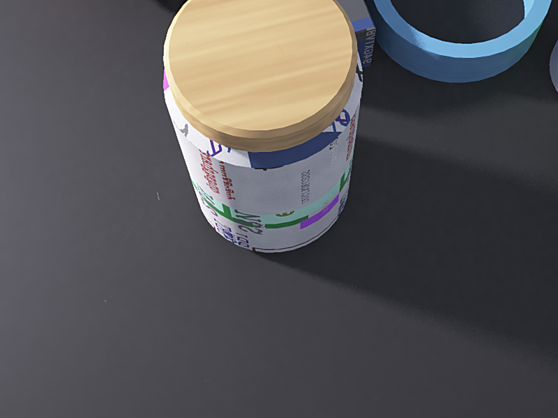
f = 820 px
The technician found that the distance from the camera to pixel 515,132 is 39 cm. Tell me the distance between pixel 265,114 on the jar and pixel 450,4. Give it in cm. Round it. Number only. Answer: 19
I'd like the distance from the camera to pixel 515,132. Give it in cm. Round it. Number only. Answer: 39
